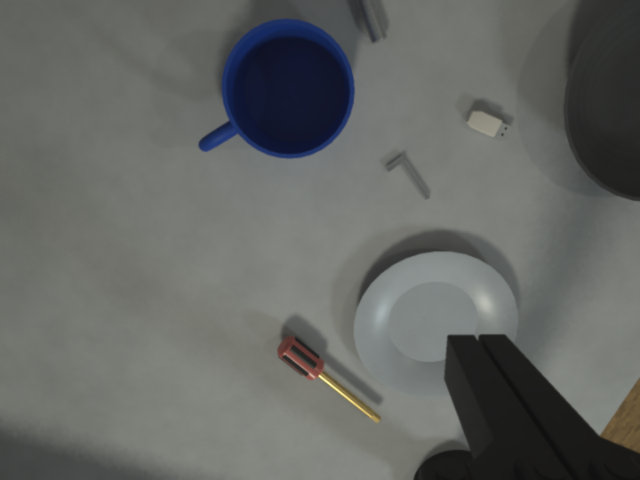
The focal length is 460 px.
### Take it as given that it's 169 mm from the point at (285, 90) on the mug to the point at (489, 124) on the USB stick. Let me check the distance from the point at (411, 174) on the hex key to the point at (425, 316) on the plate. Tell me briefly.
It comes to 137 mm.

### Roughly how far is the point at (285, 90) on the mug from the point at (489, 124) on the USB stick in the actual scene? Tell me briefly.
It comes to 169 mm.

